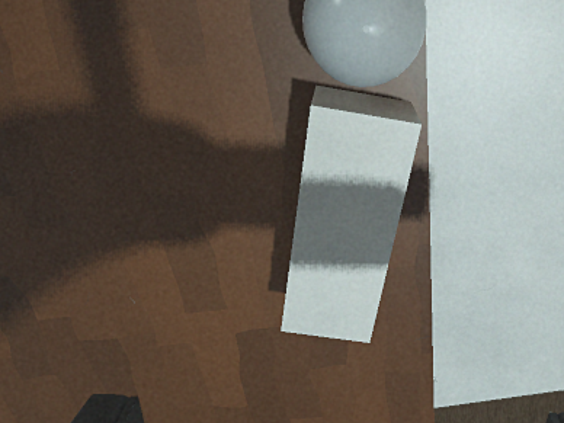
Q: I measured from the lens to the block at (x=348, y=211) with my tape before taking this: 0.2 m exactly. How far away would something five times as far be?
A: That comes to 1 m.
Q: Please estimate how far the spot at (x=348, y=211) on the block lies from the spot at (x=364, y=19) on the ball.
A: It comes to 0.069 m.
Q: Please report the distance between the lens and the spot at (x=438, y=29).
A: The camera is 0.203 m from the spot at (x=438, y=29).
